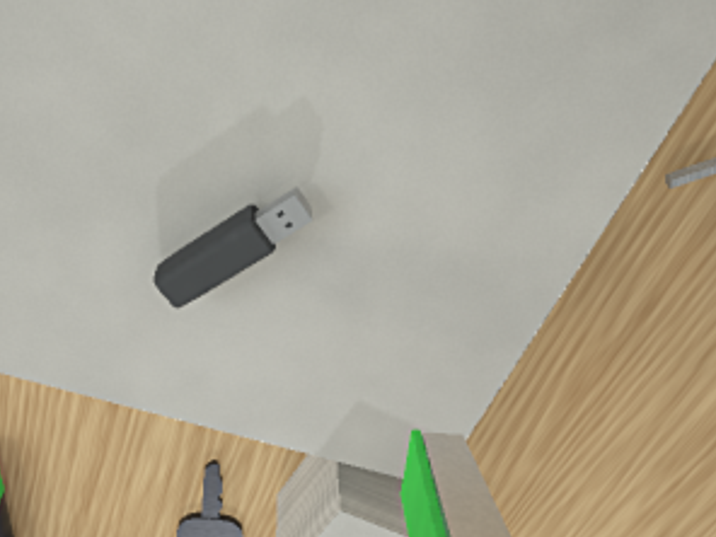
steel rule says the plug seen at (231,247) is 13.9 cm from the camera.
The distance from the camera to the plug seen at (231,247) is 13.9 cm.
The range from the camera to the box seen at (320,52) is 13.4 cm.
